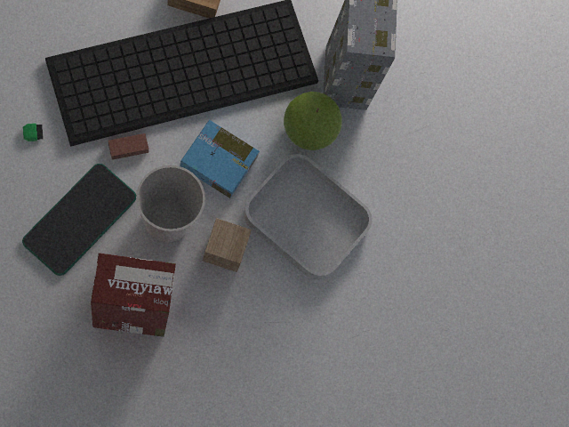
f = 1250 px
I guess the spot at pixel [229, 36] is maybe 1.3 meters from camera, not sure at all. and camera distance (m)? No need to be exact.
about 1.8 meters
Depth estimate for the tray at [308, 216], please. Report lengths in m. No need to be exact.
about 1.7 meters
